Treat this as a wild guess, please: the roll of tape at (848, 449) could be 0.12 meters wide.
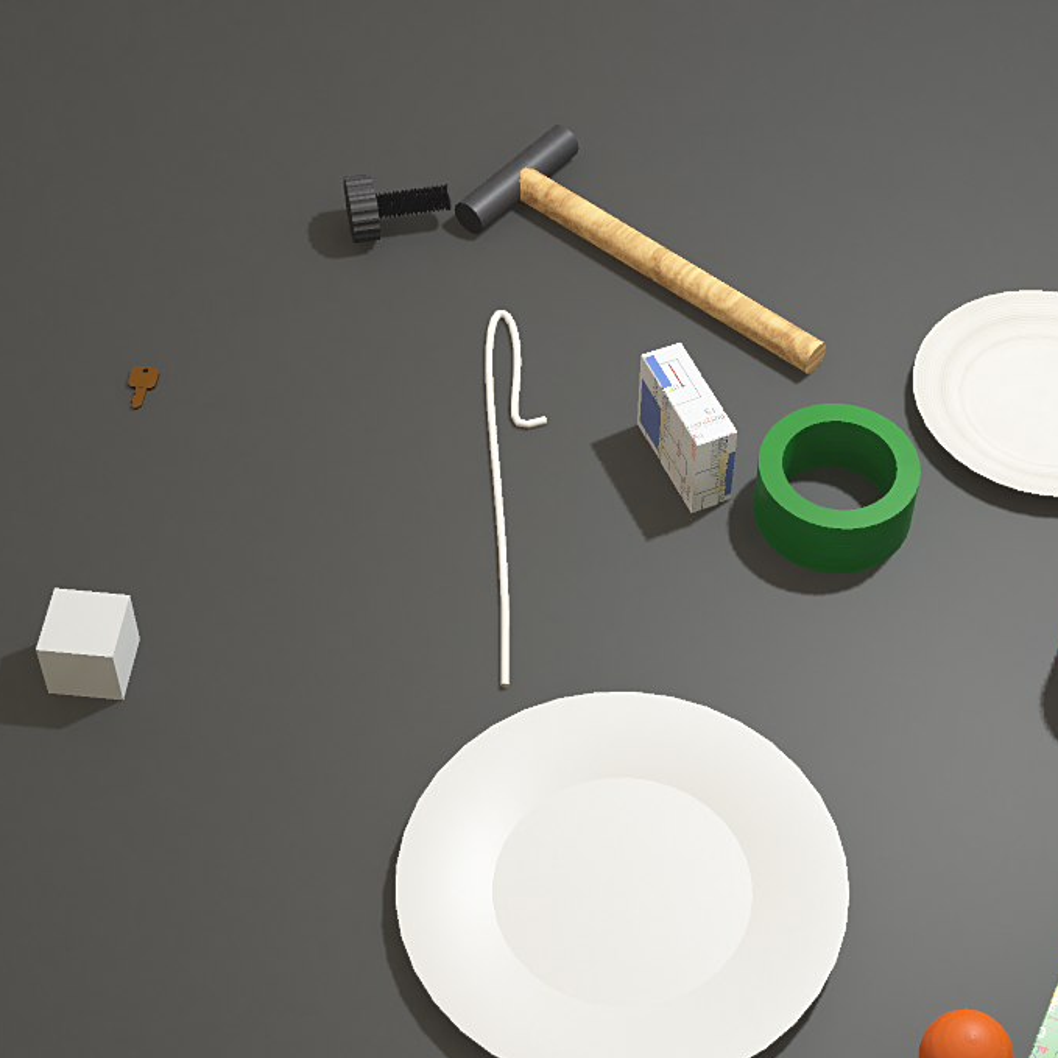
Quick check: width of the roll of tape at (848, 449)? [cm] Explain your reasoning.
Depth ~ 152.7 cm
Edge pixels: (757, 475), (914, 501)
Span in the image = sqrt((914 - 757)**2 + (501 - 475)**2) = 159 px
Focal length ~ 2340 px
Actual span = depth * span in the image / focal length = 152.7 * 159 / 2340 = 10.4 cm
